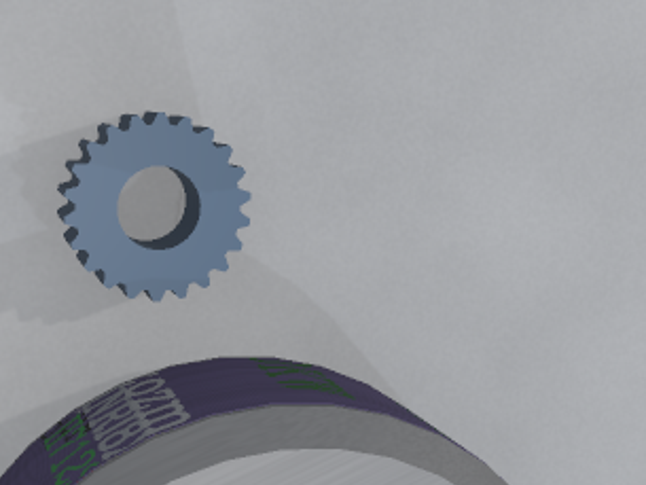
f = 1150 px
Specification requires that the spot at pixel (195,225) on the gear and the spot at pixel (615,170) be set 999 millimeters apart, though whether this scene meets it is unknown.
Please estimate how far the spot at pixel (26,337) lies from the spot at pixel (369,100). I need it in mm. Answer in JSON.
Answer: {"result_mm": 60}
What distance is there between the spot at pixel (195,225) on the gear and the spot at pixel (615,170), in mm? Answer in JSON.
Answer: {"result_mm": 69}
